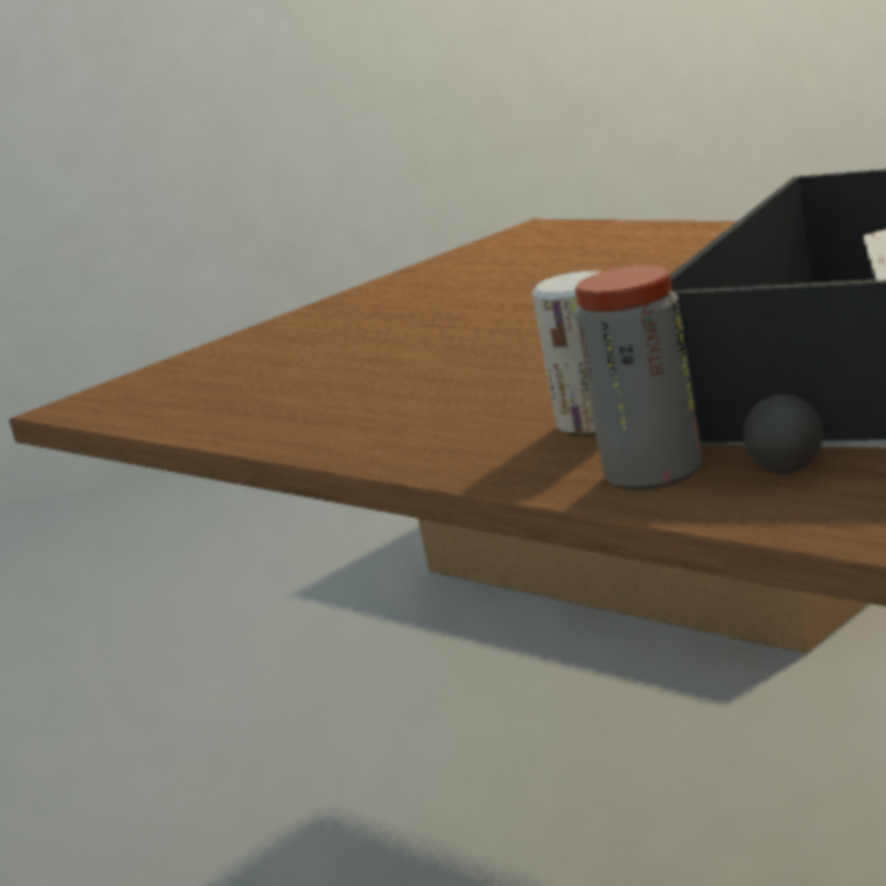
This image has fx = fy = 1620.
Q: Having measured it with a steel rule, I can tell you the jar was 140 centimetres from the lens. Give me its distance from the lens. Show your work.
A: Depth ≈ 140.0 cm (your figure)
No estimate is needed, so the answer is 140.0 cm.
